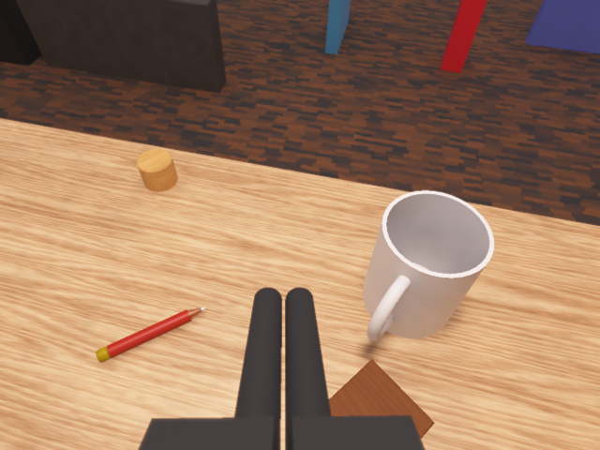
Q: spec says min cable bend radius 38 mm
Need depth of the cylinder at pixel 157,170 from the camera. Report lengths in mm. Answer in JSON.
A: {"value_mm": 429}
